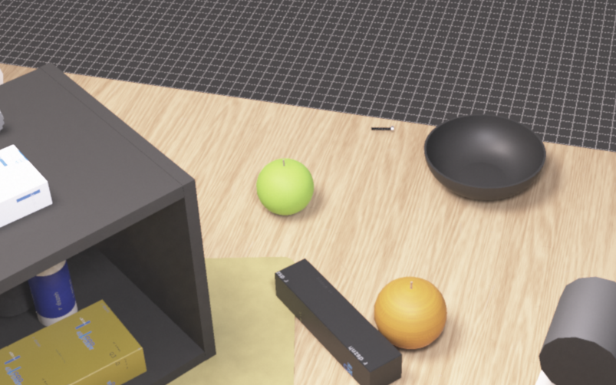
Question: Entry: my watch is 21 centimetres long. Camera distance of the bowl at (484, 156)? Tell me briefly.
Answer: Relative to the camera, the bowl at (484, 156) sits at a depth of 157 centimetres.

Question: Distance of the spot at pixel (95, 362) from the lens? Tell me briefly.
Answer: The depth of the spot at pixel (95, 362) is 123 centimetres.

